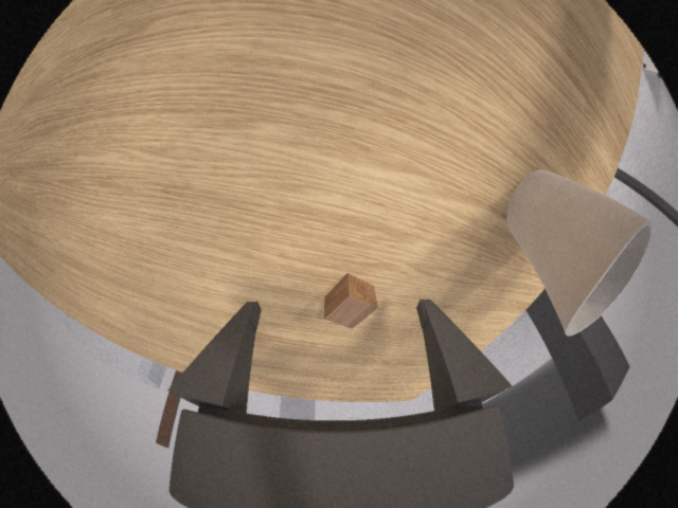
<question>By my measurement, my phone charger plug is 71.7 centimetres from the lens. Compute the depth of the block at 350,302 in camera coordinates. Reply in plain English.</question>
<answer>14.4 centimetres, roughly.</answer>
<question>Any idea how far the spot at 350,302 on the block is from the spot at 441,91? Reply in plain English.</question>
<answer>roughly 13.4 centimetres</answer>
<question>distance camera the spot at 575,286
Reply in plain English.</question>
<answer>Roughly 6.4 centimetres from the viewpoint.</answer>
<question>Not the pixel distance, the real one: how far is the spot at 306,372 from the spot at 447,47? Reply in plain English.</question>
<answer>Somewhere around 33 centimetres.</answer>
